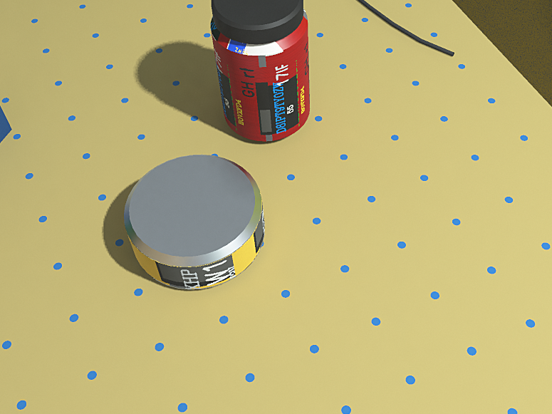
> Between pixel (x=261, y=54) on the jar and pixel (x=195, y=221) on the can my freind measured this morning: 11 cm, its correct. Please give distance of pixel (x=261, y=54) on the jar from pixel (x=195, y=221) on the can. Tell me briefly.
You said it's 11 cm.
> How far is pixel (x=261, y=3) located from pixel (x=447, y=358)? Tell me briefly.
24 cm
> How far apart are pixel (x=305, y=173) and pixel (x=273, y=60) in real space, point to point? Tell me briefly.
Straight line: 8.7 cm.
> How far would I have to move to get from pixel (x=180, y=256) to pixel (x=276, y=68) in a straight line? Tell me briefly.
Straight line: 13.3 cm.
